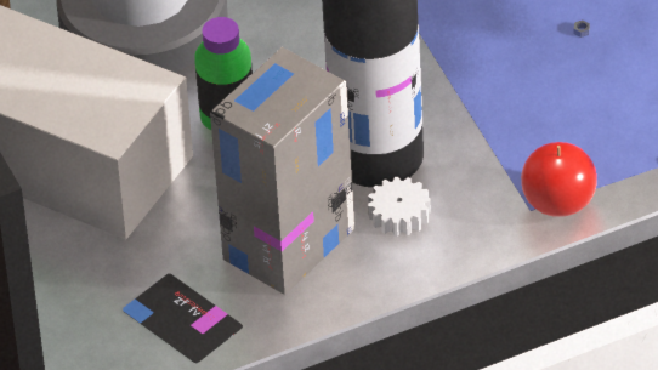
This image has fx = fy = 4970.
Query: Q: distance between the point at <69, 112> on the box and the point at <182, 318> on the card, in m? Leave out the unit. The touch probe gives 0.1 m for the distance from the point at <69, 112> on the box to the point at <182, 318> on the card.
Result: 0.1
